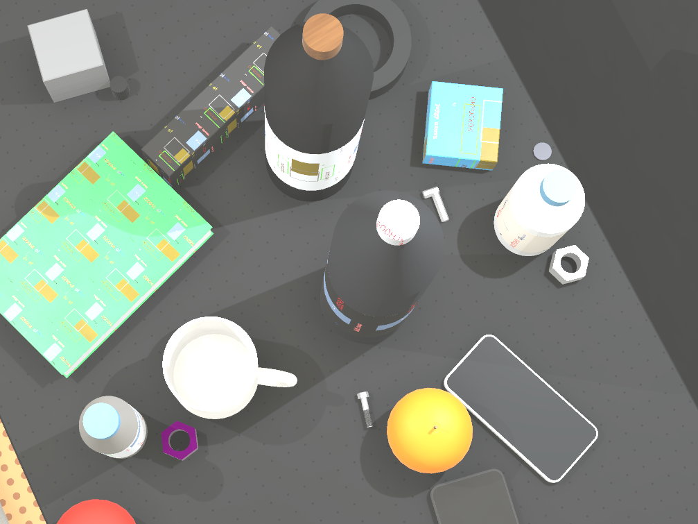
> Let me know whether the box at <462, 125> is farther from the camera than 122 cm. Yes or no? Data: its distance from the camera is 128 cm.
Yes.
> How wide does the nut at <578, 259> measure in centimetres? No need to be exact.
Approximately 4 cm.
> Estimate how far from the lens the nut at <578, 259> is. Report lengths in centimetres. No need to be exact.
Approximately 128 cm.
